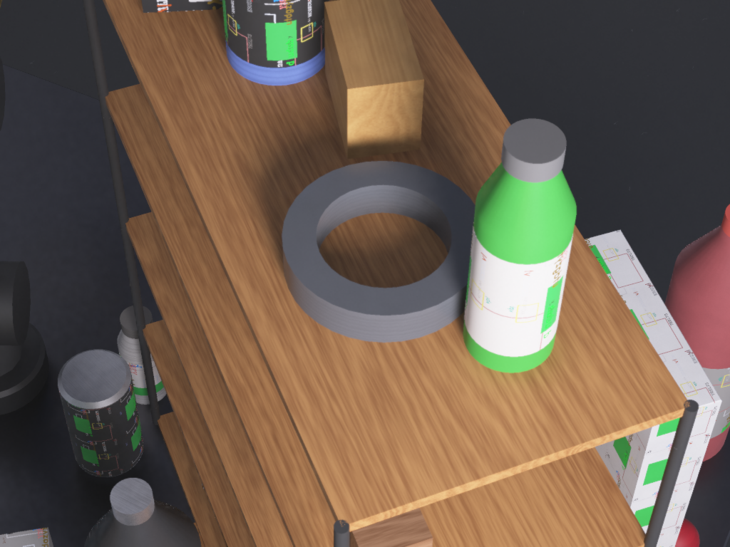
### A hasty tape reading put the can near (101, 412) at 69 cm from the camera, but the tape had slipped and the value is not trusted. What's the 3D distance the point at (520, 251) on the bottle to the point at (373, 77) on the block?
Approx. 18.7 cm

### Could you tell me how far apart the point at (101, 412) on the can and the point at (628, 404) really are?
Approx. 68.3 cm

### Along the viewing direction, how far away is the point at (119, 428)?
Approx. 144.1 cm

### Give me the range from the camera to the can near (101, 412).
Approx. 141.1 cm

